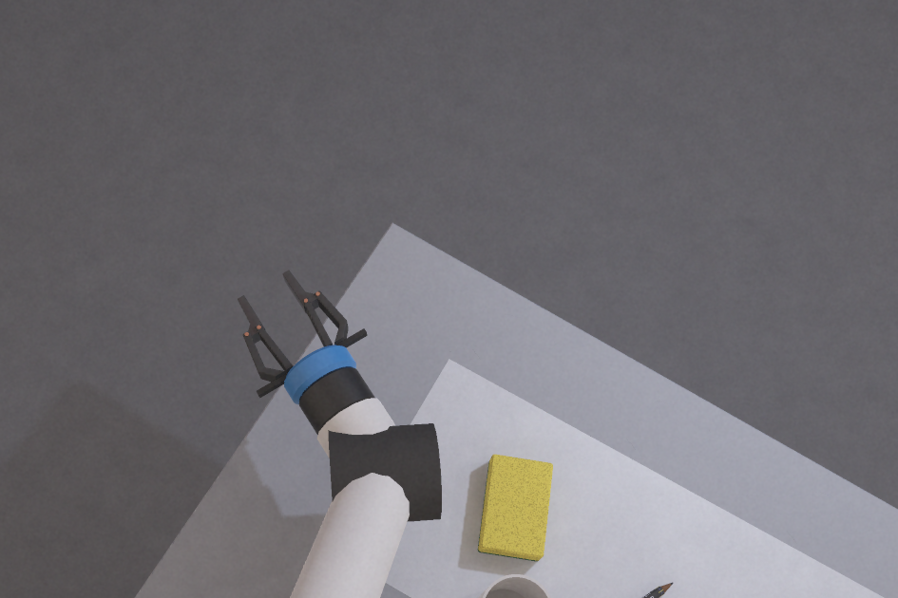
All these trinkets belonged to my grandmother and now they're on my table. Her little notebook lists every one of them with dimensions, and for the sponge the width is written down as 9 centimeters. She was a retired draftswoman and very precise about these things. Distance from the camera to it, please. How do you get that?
Actual size ≈ 9.0 cm, as given
Edges: (484, 503), (547, 511)
Size in the image = √((547 − 484)² + (511 − 503)²) = 64 px
Focal length ≈ 1040 px
Distance from the camera = focal length × actual size / size in the image = 1040 × 9.0 / 64 = 146.2 cm
